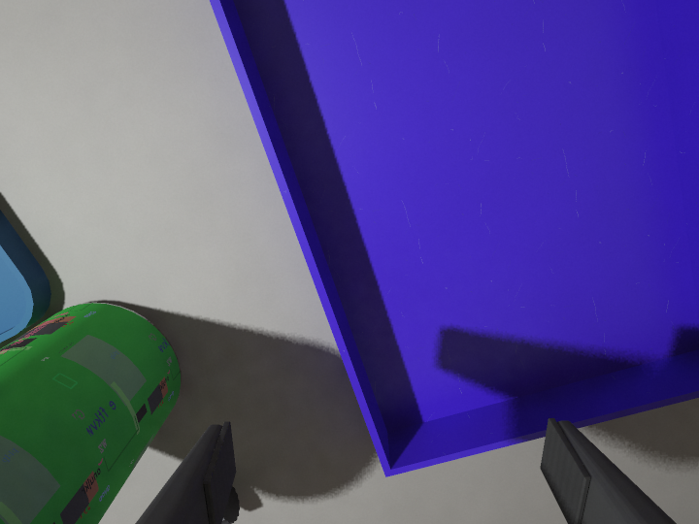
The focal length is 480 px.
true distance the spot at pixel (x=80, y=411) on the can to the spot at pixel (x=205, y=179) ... 0.09 m.
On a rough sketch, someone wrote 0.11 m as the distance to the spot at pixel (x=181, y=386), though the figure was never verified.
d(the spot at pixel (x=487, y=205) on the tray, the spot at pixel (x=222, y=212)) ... 0.11 m.
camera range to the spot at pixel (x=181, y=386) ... 0.22 m.
